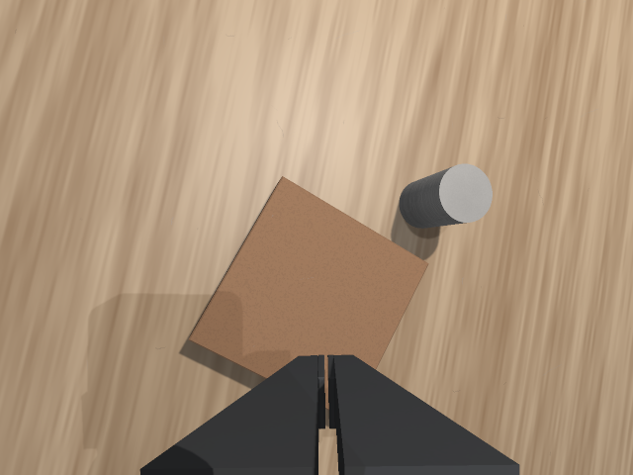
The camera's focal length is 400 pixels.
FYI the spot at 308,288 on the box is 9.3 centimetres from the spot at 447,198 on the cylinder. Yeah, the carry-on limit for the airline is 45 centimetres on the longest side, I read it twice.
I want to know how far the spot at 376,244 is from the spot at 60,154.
~19 centimetres

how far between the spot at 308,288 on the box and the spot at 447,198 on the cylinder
9.3 centimetres

